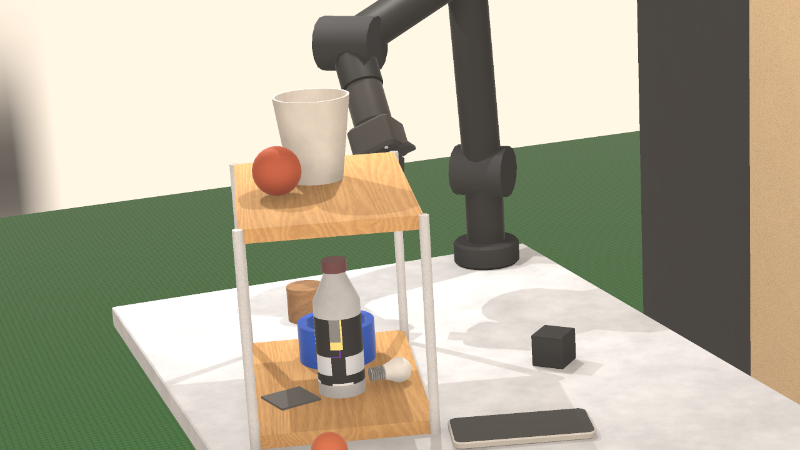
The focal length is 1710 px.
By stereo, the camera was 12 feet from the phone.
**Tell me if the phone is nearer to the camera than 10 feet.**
no

